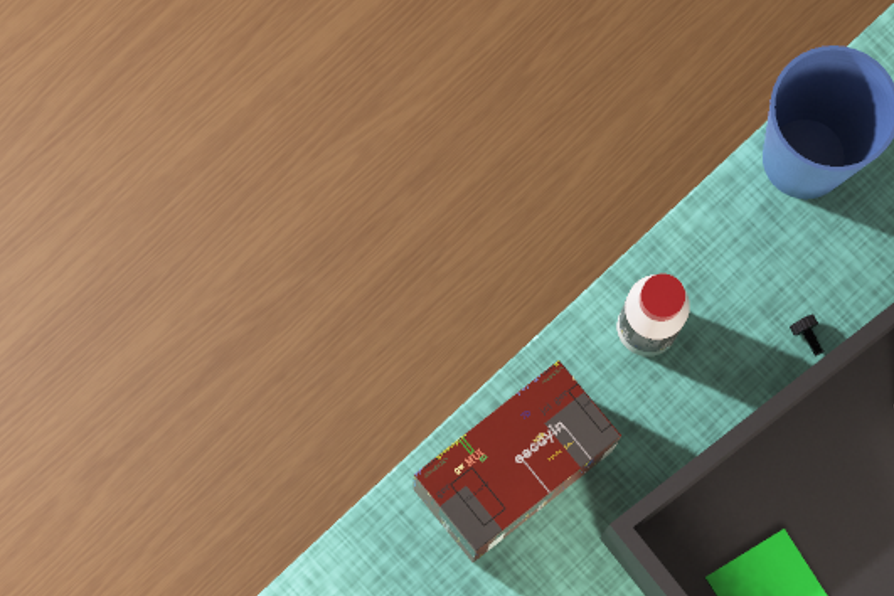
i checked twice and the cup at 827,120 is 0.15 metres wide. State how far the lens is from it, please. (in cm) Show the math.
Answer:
Physical span = 15.0 cm, as given
Endpoints: (768, 174), (879, 64)
Span in the image = √((879 - 768)² + (174 - 64)²) = 156 px
Focal length ≈ 2230 px
Depth = focal length · physical span / span in the image = 2230 · 15.0 / 156 = 214.4 cm
